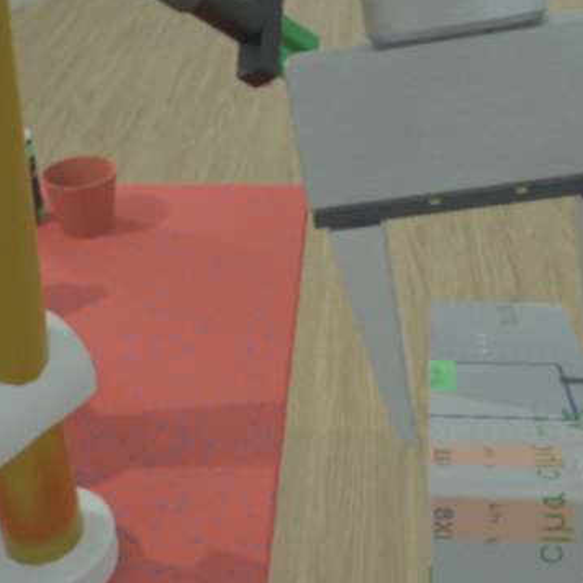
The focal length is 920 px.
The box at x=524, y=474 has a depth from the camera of 310 mm.
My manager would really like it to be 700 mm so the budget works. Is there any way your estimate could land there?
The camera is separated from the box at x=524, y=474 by 310 mm.
